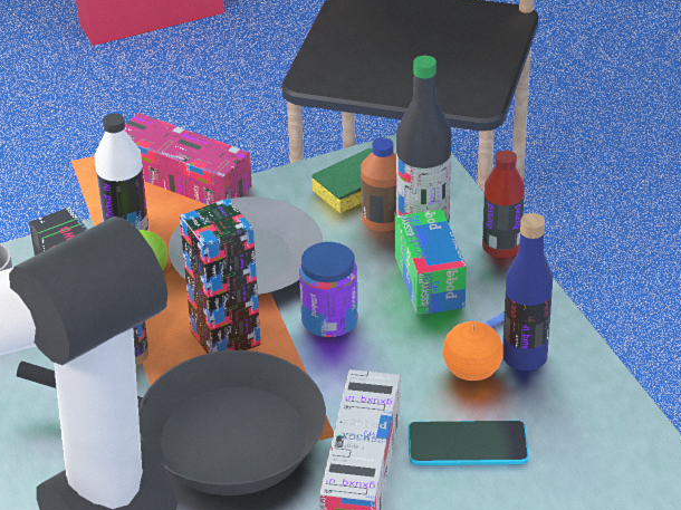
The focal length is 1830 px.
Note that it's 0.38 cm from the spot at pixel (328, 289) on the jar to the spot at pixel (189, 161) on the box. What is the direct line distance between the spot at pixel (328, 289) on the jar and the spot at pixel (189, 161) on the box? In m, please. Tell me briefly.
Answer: It looks closer to 0.38 m, so I'd double-check that 0.38 cm.
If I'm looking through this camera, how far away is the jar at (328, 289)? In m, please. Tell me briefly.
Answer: The jar at (328, 289) sits about 2.42 m away.
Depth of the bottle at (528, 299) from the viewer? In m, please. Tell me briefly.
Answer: I'd estimate 2.35 m.
